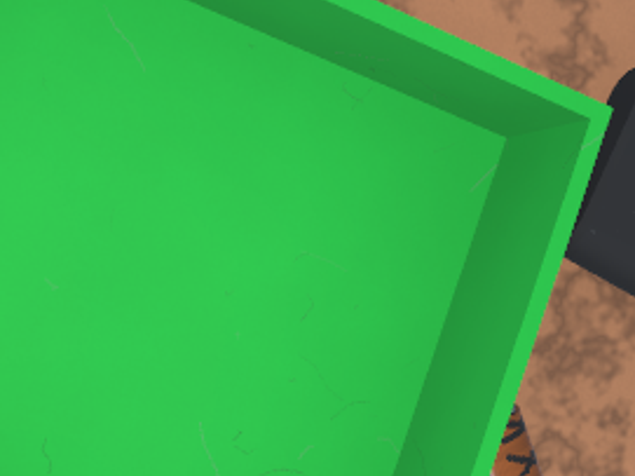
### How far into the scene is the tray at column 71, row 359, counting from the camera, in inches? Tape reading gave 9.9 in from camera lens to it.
9.9

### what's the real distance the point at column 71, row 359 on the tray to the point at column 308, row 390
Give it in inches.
2.1

